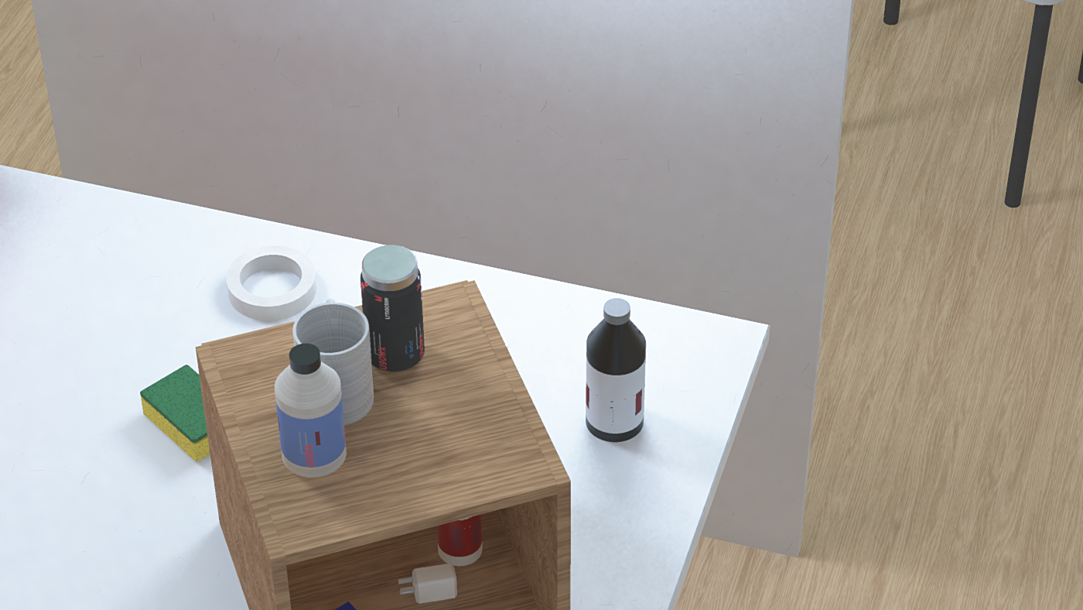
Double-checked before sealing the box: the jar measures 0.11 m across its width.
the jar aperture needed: 0.11 m
